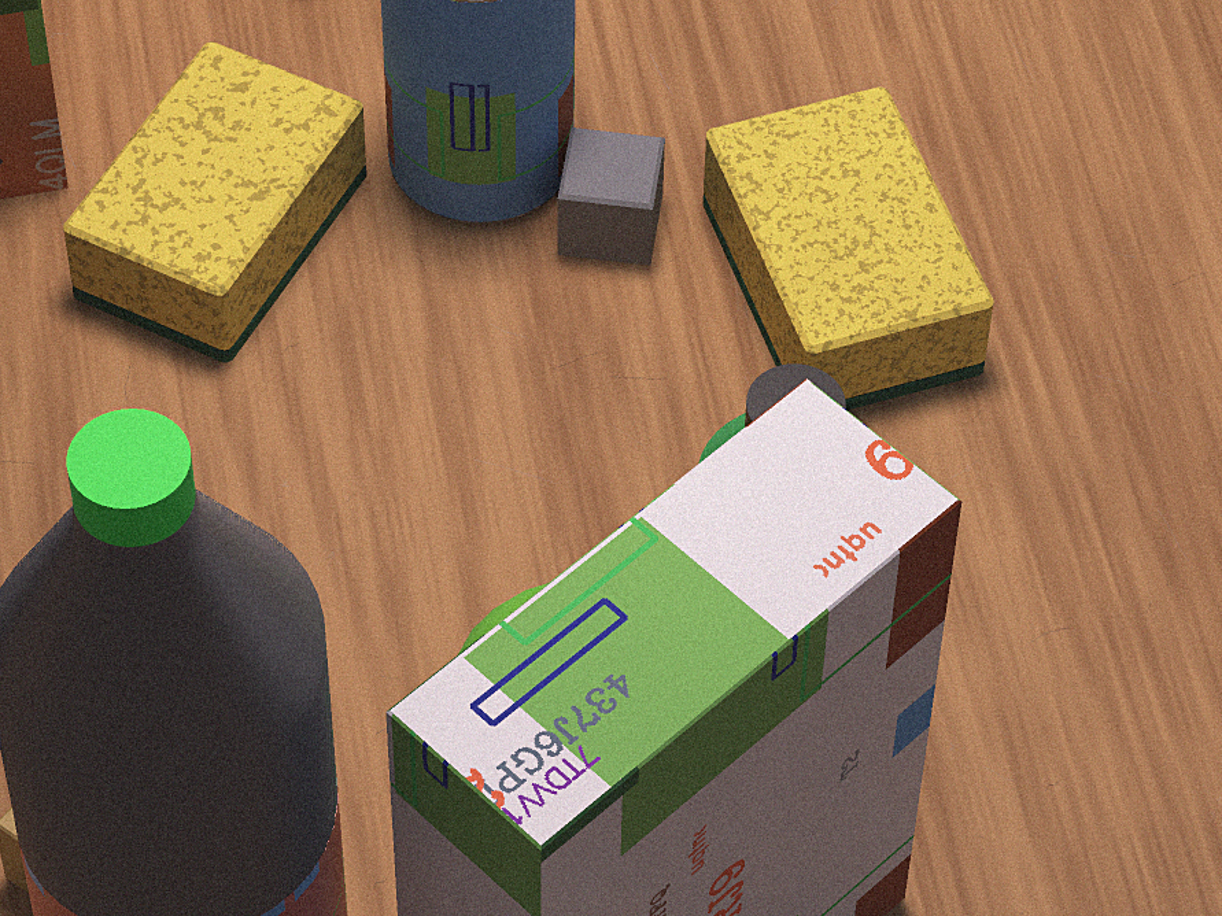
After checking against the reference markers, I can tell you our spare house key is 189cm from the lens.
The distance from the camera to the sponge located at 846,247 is 136cm.
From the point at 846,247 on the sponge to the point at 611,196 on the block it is 8cm.
